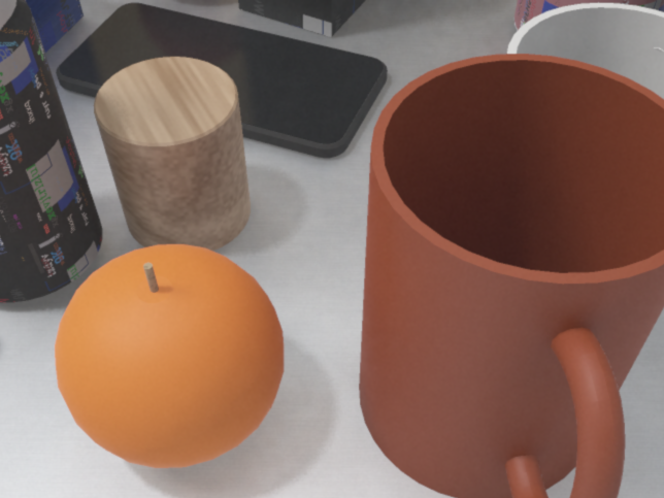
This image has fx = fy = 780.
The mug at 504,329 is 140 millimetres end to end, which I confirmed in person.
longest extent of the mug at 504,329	140 millimetres
